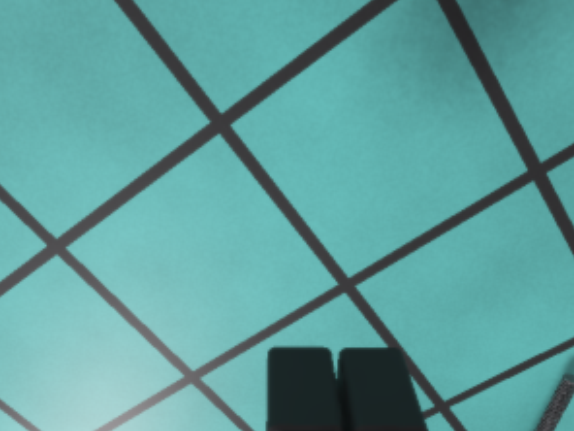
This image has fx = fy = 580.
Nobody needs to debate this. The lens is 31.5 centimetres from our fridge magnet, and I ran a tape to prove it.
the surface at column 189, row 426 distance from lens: 14.3 centimetres
